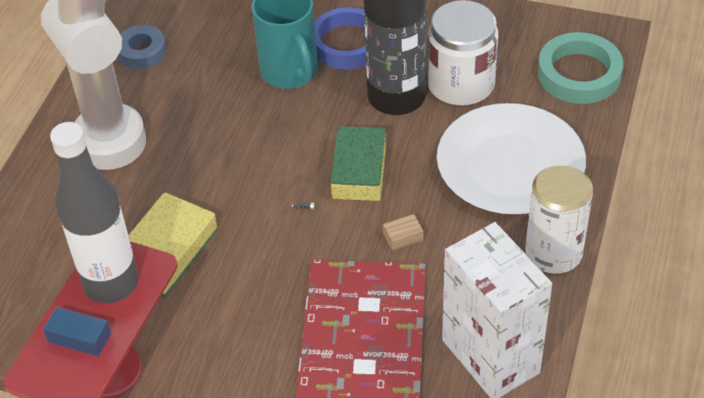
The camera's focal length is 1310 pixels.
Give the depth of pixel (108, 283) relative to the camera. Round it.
135 centimetres

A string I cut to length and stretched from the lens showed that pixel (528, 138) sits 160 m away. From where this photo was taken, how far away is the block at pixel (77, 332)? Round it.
133 centimetres

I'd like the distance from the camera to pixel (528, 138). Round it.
About 164 centimetres, going by the photo. Is 160 m a typo?

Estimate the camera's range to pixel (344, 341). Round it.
145 centimetres

